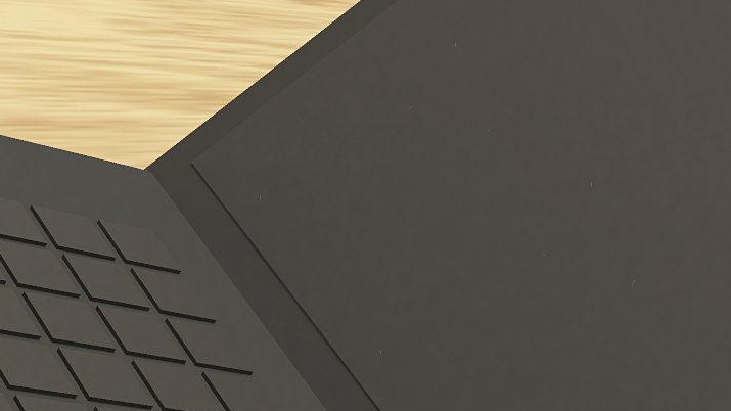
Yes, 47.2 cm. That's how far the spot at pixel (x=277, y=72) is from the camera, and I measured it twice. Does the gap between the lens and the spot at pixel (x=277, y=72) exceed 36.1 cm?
Yes
